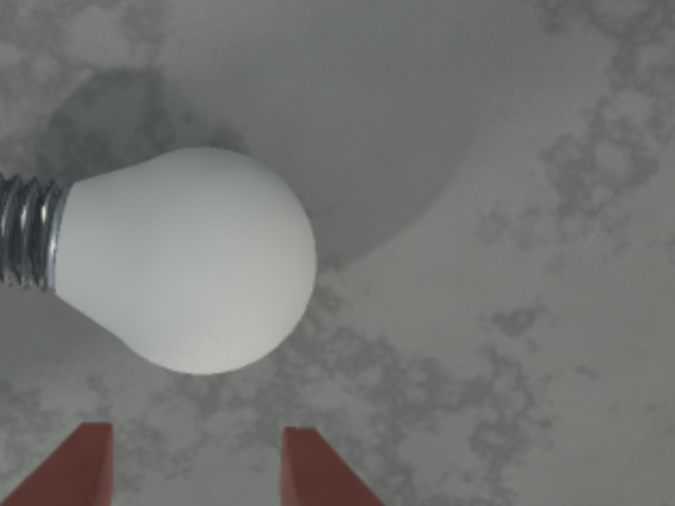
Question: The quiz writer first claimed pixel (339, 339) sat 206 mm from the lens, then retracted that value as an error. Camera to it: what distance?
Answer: Approx. 267 mm

